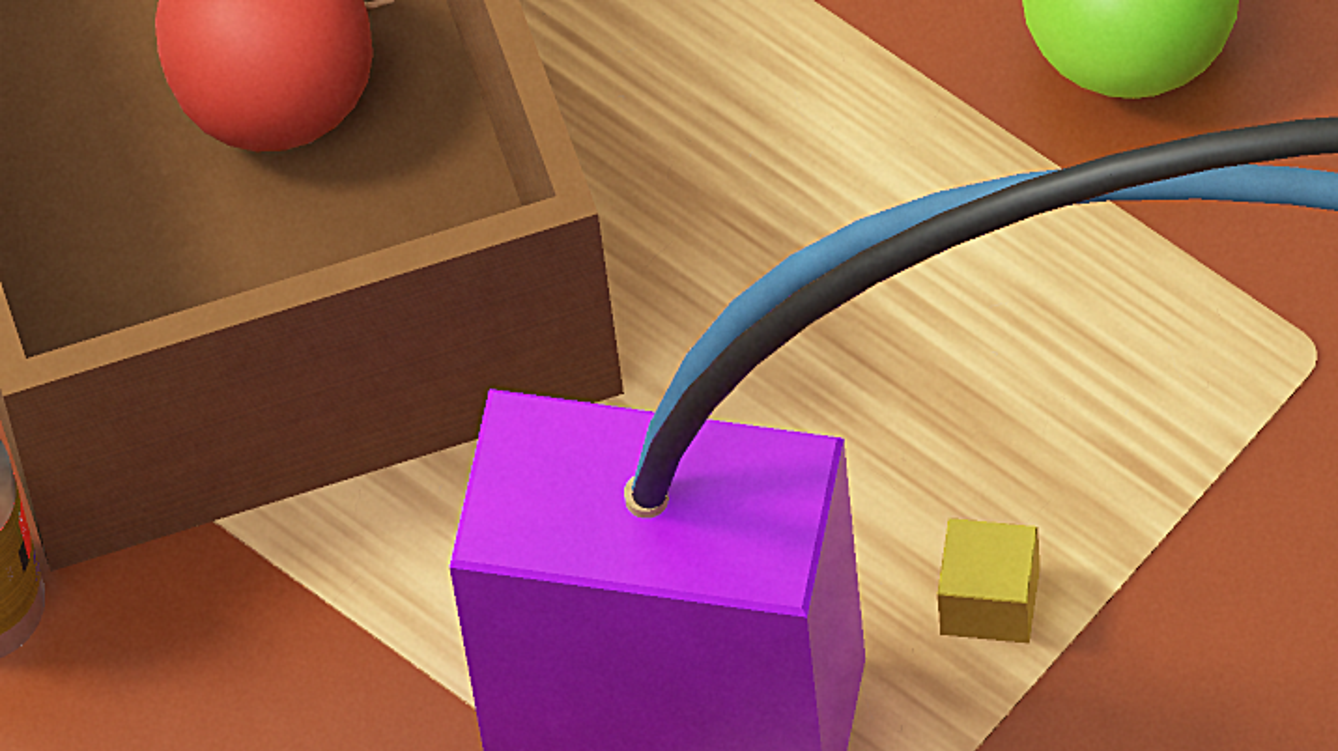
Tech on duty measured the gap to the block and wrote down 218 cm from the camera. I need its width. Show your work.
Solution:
Distance from the camera = 218.0 cm (from the question)
Edges: (941, 576), (1036, 585)
Apparent size = sqrt((1036 - 941)^2 + (585 - 576)^2) = 95 px
Focal length ≈ 8890 px
Real size = distance from the camera * apparent size / focal length = 218.0 * 95 / 8890 = 2.3 cm
